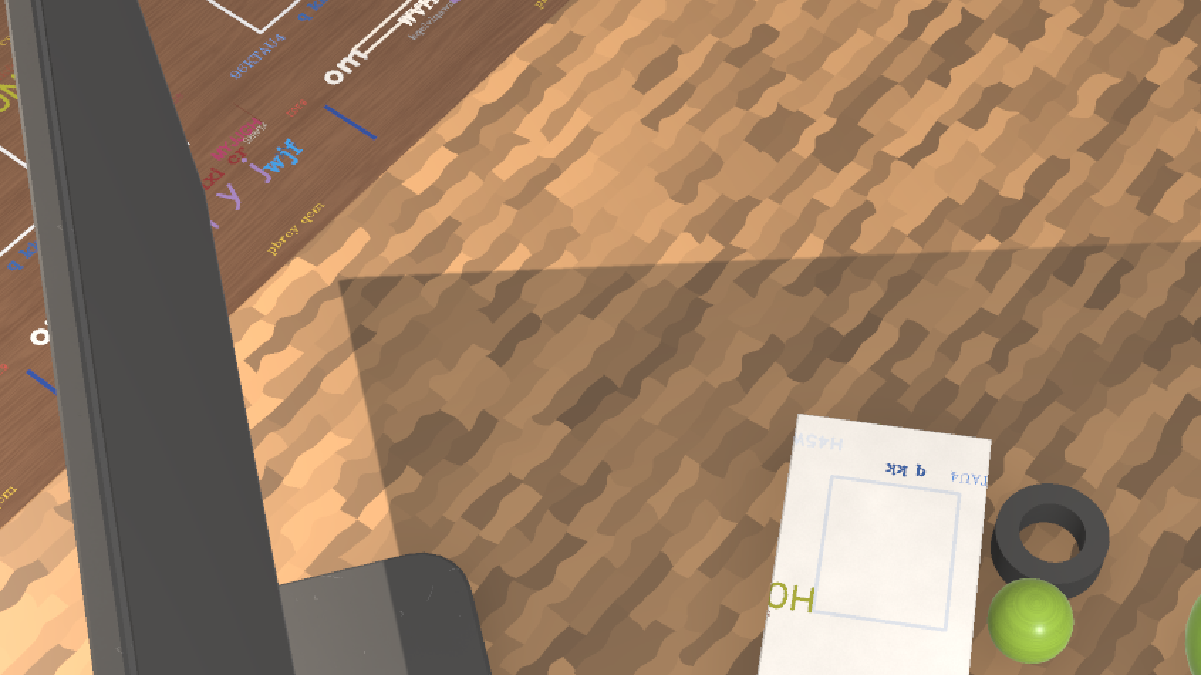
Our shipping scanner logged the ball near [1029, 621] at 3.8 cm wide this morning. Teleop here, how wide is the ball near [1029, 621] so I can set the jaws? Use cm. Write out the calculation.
Actual span = 3.8 cm (your figure)
Answer: 3.8 cm
